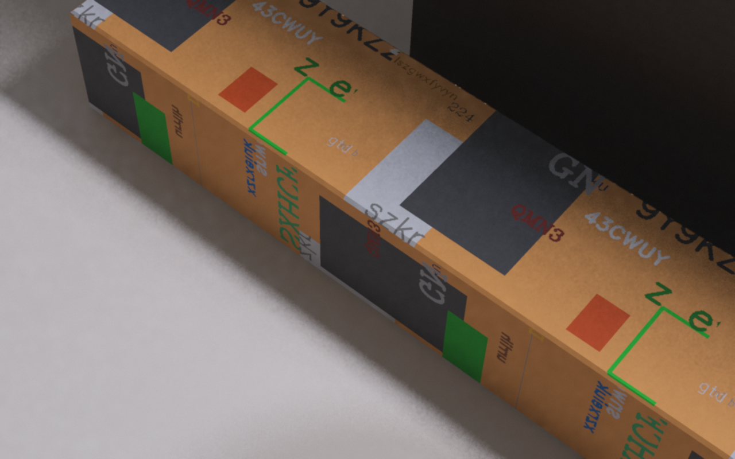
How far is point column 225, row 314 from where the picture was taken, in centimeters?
Roughly 33 cm.

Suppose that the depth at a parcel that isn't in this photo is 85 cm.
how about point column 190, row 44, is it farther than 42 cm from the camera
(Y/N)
N

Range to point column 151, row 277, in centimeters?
That's 34 cm.

